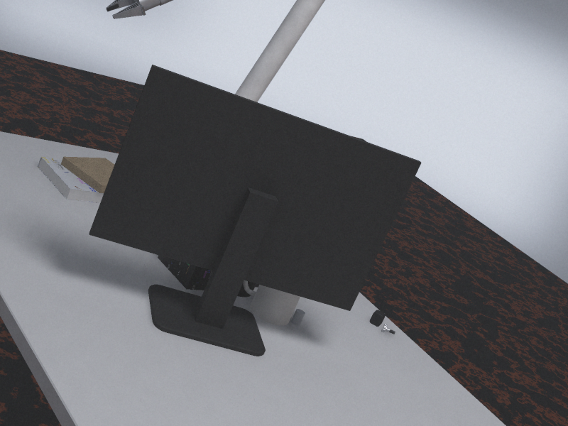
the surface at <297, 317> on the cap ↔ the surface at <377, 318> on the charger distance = 0.25 m
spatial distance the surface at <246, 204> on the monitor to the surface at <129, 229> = 0.21 m
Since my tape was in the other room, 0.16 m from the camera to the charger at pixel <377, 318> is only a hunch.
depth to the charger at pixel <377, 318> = 2.08 m
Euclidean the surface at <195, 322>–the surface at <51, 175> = 0.59 m
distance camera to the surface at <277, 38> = 2.29 m
